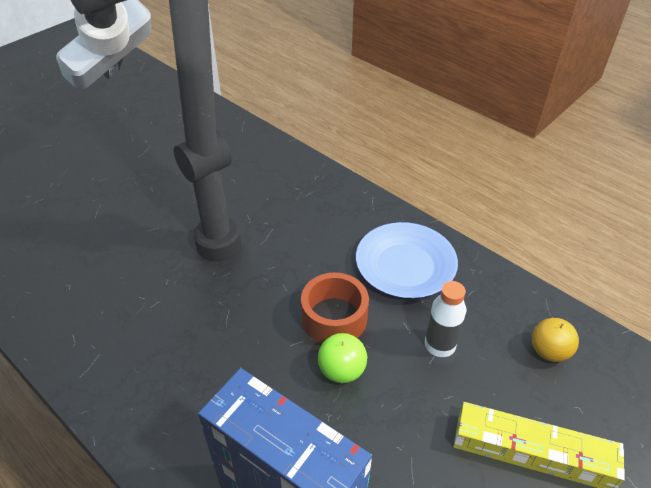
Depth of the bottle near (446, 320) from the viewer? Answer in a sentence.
Seen from the camera, the bottle near (446, 320) lies at a depth of 790 mm.
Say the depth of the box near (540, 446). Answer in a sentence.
Along the camera's viewing axis, the box near (540, 446) is 722 mm out.
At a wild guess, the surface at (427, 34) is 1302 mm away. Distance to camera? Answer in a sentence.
In camera coordinates, the surface at (427, 34) has a depth of 2316 mm.
